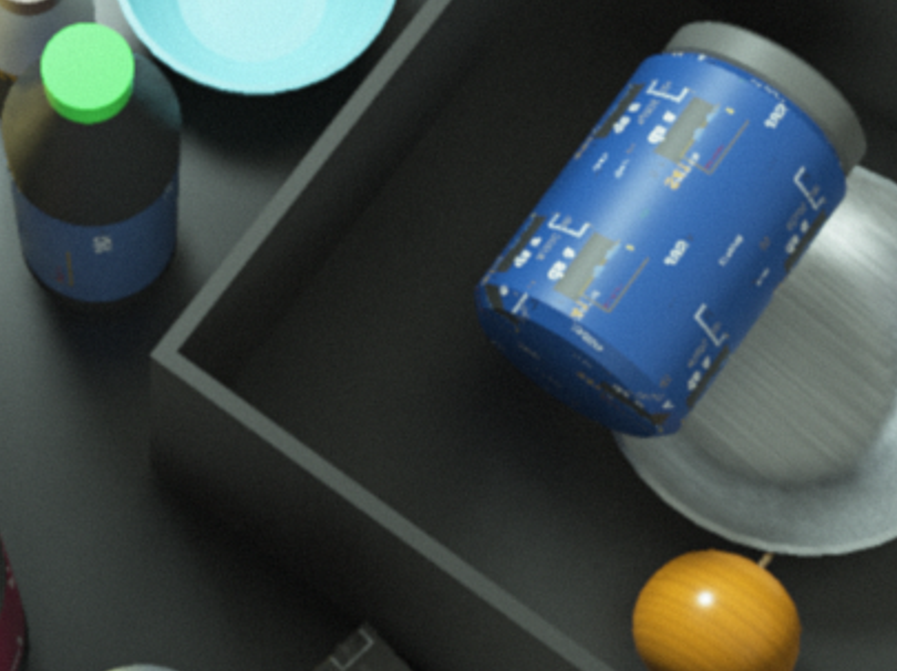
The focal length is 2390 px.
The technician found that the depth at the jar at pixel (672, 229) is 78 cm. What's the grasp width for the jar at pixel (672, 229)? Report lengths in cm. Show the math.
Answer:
Depth = 78.0 cm (your figure)
Edge pixels: (576, 152), (771, 298)
Size in the image = sqrt((771 - 576)**2 + (298 - 152)**2) = 244 px
Real size = depth * size in the image / focal length = 78.0 * 244 / 2390 = 8.0 cm
